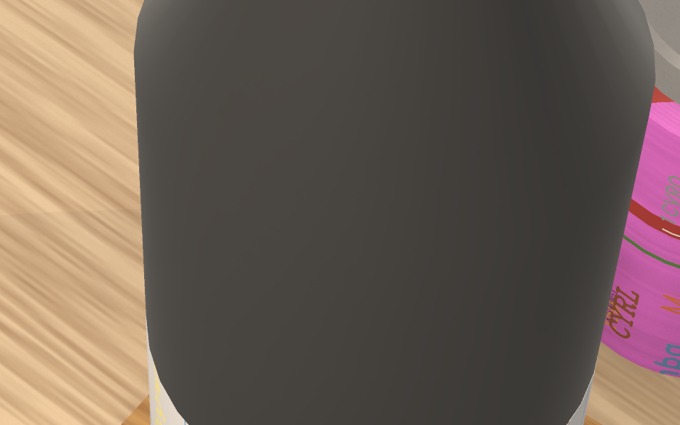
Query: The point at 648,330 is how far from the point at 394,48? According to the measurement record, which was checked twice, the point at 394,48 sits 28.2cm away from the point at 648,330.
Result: 28.2cm
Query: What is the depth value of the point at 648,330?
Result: 64cm
